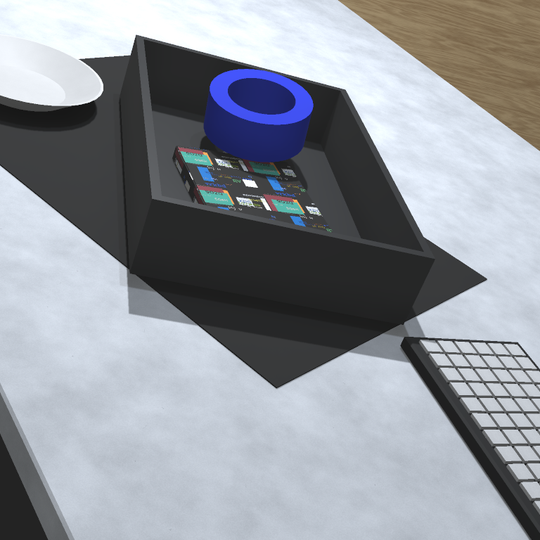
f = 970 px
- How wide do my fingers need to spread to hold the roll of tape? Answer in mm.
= 112
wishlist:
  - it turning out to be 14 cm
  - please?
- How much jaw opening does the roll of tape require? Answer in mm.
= 112
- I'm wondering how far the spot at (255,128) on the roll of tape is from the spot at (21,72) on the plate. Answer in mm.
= 282
